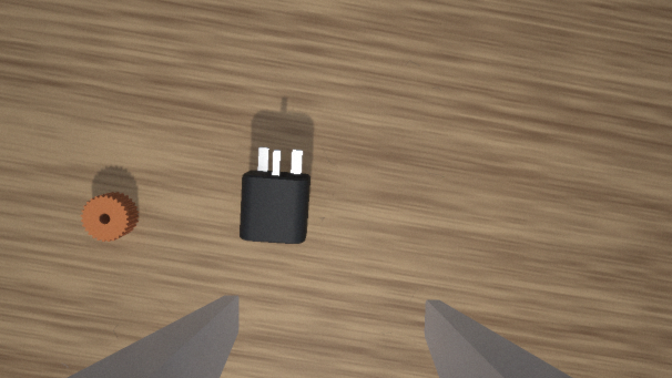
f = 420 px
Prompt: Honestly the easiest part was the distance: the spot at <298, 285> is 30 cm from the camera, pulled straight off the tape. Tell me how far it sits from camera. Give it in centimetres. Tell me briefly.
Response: The spot at <298, 285> is at a depth of 30 cm.

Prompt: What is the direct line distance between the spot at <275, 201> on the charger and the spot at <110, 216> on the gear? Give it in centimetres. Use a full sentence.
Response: Taking depth into account, the spot at <275, 201> on the charger and the spot at <110, 216> on the gear are 11.3 cm apart.

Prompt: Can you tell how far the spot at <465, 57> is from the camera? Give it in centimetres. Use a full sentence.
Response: Measured from the camera, the spot at <465, 57> is 27.9 cm away.

